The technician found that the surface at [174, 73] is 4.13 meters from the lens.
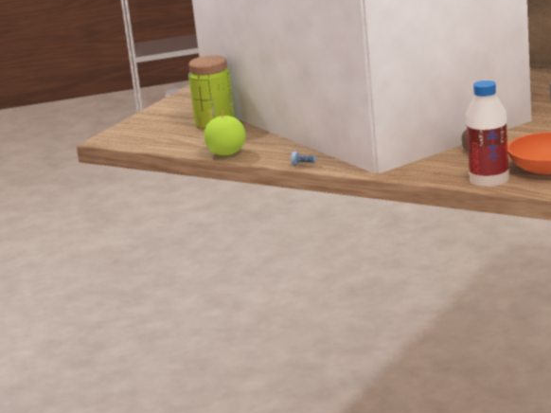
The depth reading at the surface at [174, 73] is 4.13 meters.
